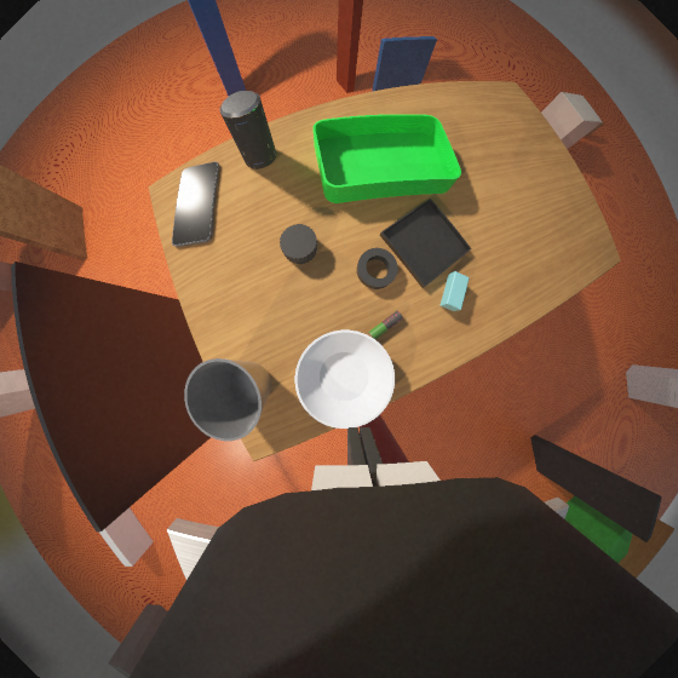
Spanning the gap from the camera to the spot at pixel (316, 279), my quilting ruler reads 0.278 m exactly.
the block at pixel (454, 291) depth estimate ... 0.262 m.
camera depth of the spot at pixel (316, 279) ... 0.278 m.
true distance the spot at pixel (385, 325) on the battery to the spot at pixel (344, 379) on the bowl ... 0.067 m.
